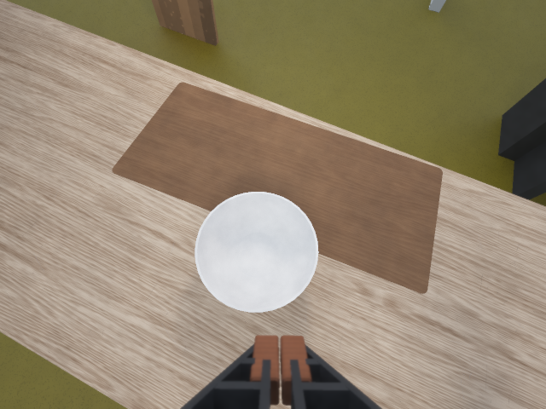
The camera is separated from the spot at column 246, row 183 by 43.7 cm.
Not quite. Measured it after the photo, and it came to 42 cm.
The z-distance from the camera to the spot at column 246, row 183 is 42 cm.
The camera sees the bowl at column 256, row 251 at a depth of 37.1 cm.
